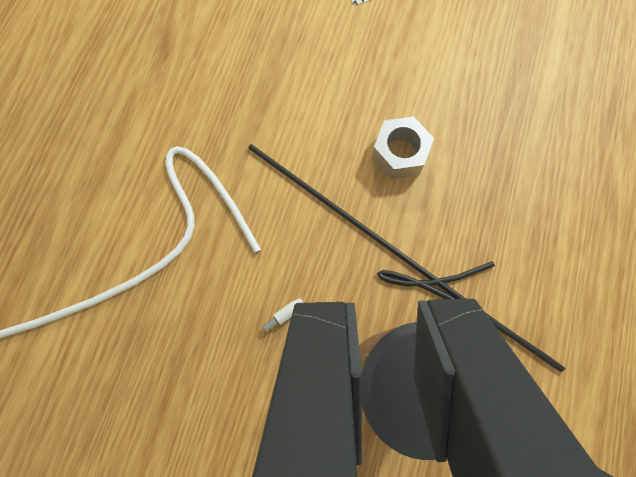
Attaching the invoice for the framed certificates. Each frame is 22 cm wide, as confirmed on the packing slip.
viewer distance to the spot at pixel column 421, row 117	34.8 cm
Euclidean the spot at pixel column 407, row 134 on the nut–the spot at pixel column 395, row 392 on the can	21.5 cm
